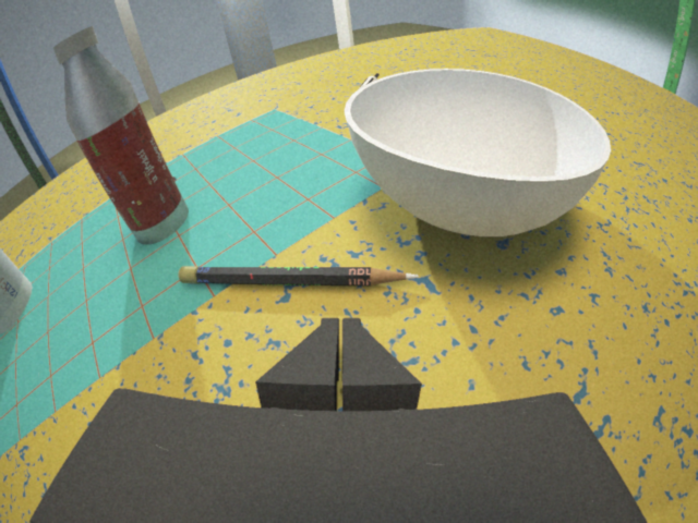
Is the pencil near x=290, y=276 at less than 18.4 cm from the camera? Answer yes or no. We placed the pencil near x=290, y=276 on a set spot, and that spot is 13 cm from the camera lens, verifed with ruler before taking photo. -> Yes.
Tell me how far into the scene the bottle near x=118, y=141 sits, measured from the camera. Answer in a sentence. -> The camera is 12.3 cm from the bottle near x=118, y=141.
